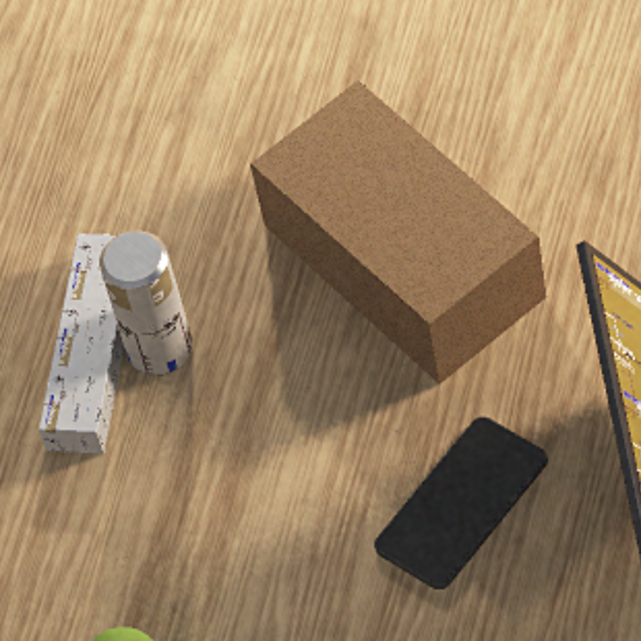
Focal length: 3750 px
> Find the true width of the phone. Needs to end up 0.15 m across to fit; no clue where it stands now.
~0.07 m
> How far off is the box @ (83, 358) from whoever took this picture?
~2.95 m
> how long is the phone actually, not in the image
~0.14 m
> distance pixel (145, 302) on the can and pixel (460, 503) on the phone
~0.29 m
